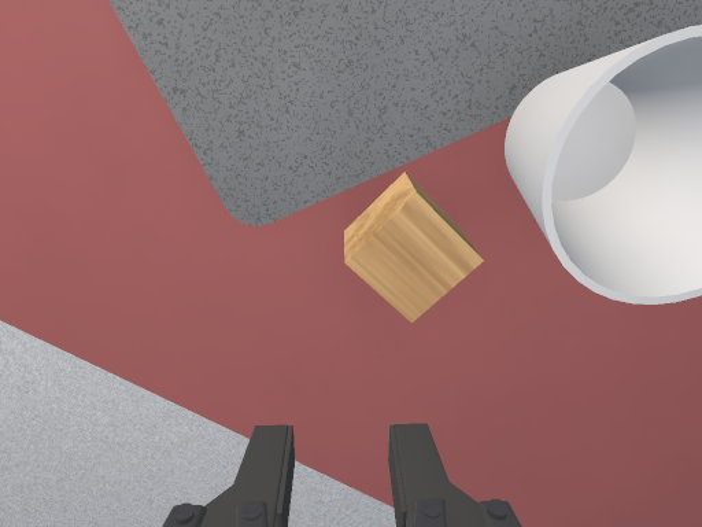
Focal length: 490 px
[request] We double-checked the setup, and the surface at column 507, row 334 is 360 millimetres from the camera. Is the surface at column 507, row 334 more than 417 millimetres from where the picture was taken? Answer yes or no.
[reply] no
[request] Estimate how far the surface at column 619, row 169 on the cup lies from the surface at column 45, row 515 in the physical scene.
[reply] approx. 1924 millimetres
